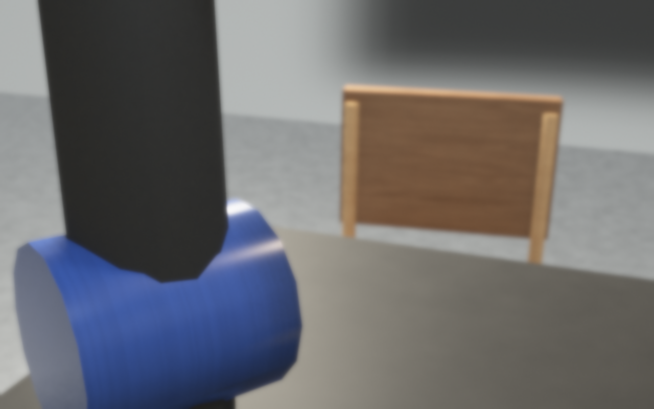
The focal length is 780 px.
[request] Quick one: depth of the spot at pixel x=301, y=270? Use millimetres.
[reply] 882 mm, roughly.
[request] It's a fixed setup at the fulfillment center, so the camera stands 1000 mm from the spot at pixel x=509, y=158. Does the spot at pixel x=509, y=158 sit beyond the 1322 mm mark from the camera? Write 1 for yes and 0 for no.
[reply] 0
